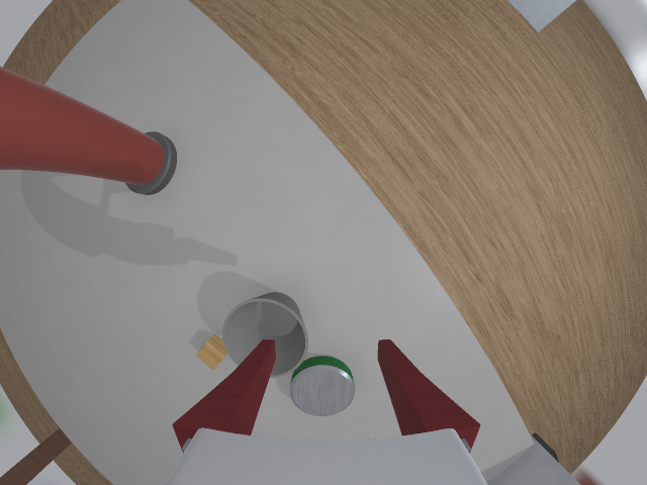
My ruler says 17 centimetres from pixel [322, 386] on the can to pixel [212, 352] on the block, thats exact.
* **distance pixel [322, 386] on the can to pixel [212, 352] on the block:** 17 centimetres
